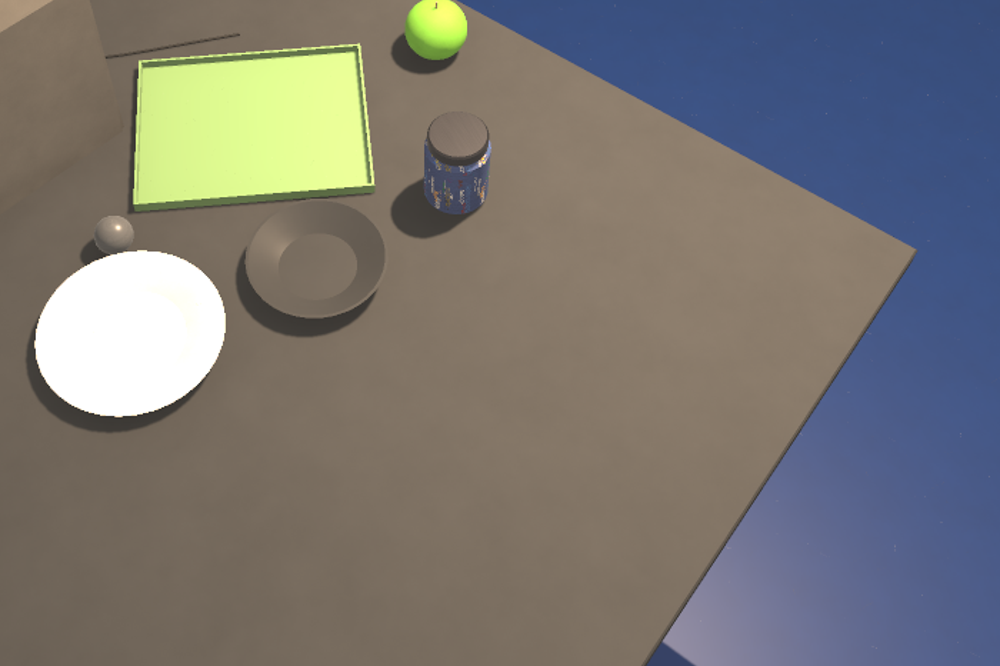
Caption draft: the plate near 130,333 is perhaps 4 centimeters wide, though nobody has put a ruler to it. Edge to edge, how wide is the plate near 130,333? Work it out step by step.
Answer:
Distance ≈ 126.9 cm
Opposite edges: (36, 333), (223, 333)
Apparent size = 223 − 36 = 187 px
Focal length ≈ 1310 px
Real size = distance × apparent size / focal length = 126.9 × 187 / 1310 = 18.1 cm
